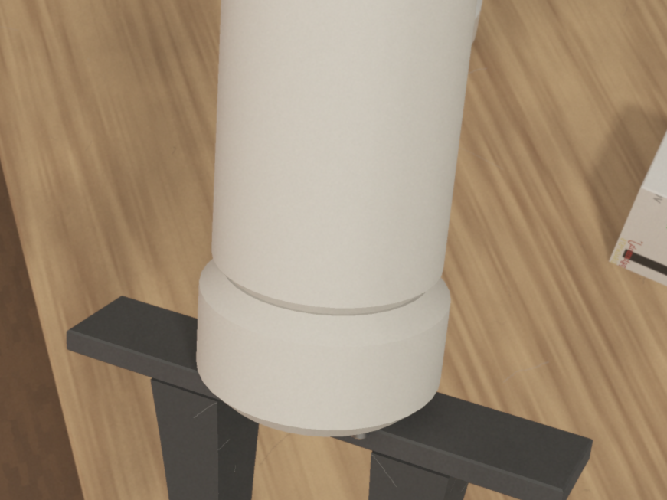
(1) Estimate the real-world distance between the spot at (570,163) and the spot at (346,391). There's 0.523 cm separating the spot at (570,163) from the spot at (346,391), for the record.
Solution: Roughly 0.523 m. The 0.523 cm figure must have the wrong number or unit.
